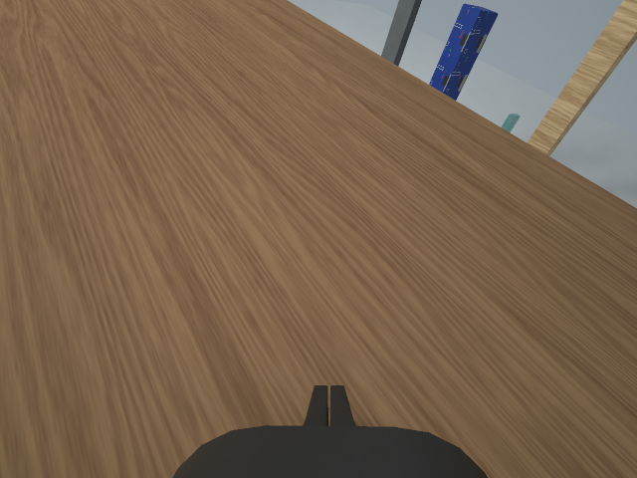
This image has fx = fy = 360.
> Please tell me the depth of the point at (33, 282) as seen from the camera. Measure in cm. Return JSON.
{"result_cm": 16.9}
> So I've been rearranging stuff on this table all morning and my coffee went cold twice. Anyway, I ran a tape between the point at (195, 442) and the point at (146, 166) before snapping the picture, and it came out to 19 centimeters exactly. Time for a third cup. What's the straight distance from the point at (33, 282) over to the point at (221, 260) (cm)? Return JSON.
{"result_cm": 8.8}
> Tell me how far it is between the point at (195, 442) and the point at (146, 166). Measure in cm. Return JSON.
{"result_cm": 19}
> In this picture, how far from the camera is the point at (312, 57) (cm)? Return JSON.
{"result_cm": 53.2}
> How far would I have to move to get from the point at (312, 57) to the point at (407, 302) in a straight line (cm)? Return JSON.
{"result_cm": 44.5}
